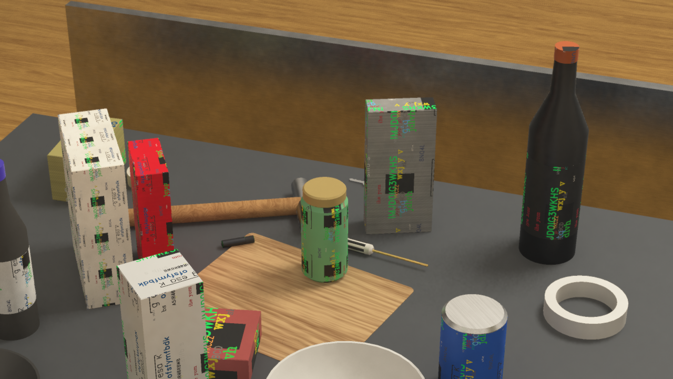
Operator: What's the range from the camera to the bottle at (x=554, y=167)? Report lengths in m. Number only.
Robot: 1.68
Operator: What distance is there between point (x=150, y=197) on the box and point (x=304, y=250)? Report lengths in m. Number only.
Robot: 0.21
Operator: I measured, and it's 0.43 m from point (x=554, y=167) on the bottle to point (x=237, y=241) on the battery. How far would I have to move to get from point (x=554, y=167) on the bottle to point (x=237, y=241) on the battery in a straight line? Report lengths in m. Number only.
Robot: 0.43
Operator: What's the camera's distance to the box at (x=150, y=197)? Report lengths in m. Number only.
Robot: 1.61
